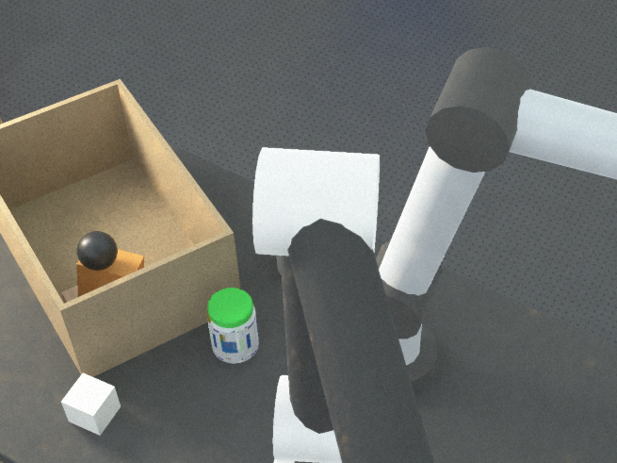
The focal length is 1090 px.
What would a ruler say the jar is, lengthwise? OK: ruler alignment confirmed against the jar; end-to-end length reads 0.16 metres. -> 0.16 metres.
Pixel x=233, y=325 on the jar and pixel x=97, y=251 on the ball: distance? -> 0.3 metres.
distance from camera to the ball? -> 2.14 metres.
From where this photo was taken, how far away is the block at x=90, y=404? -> 2.09 metres.
